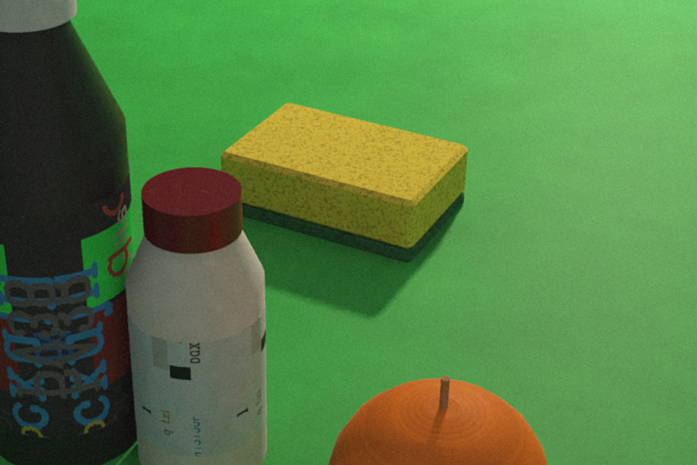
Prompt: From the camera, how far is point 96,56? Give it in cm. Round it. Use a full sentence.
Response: The distance from the camera to point 96,56 is 73 centimetres.

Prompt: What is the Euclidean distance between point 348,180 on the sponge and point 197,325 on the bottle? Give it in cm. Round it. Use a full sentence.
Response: As the crow flies, point 348,180 on the sponge to point 197,325 on the bottle is 17 centimetres.

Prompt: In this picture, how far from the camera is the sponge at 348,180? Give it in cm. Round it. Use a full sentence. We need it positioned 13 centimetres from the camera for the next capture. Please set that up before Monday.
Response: The camera is separated from the sponge at 348,180 by 56 centimetres.

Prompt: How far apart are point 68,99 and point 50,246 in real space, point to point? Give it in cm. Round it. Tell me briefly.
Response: Straight-line distance, point 68,99 to point 50,246: 4 centimetres.

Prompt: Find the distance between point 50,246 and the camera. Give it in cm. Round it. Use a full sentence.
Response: The range from the camera to point 50,246 is 40 centimetres.

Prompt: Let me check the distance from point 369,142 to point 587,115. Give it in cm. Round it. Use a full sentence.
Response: Taking depth into account, point 369,142 and point 587,115 are 15 centimetres apart.

